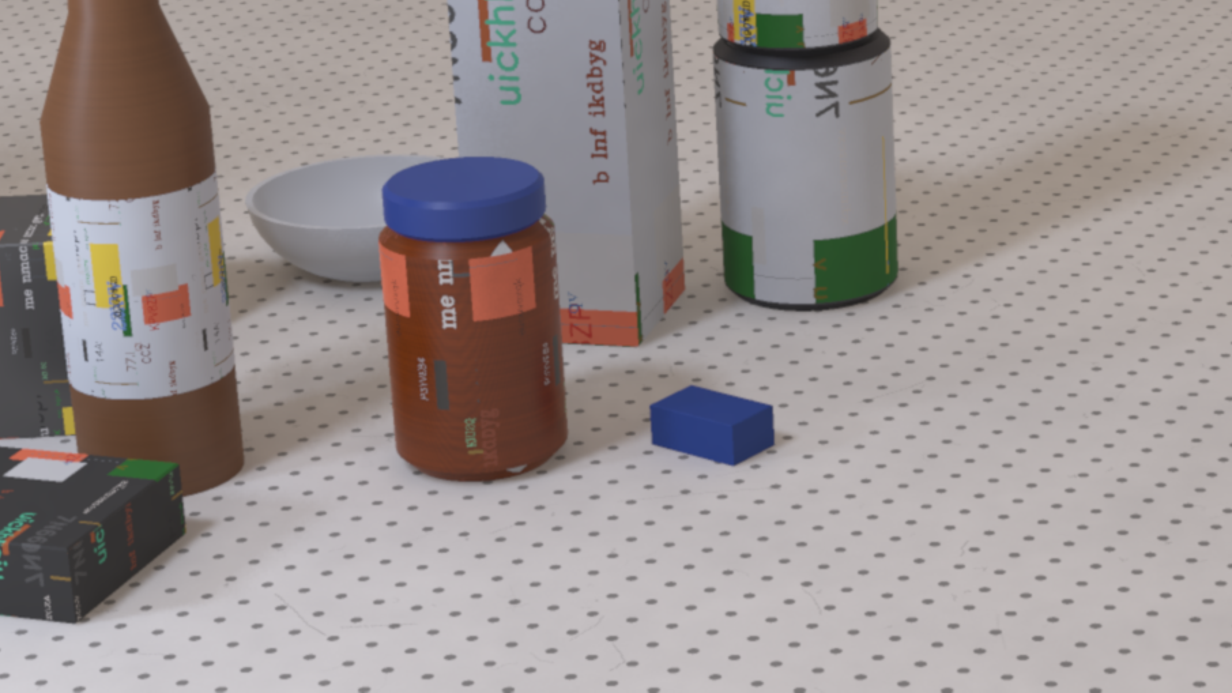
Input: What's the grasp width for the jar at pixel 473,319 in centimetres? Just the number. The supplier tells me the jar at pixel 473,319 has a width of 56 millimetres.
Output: 5.6
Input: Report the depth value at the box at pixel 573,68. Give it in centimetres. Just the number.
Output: 114.2
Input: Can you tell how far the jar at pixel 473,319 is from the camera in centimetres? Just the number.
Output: 103.4
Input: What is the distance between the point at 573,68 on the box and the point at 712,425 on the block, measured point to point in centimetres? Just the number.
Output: 15.3
